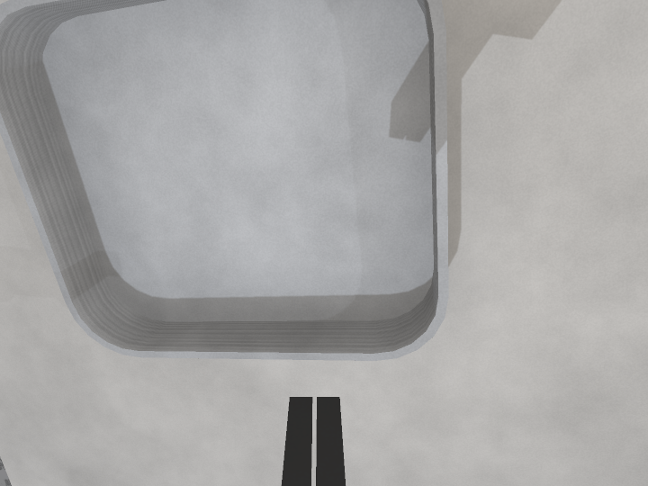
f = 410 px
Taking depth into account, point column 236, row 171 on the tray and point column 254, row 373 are 0.12 meters apart.
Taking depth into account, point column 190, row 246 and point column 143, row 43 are 0.09 meters apart.
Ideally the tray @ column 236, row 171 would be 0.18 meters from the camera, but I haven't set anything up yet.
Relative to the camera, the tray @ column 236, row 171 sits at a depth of 0.19 meters.
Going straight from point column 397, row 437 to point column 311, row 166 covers 0.16 meters.
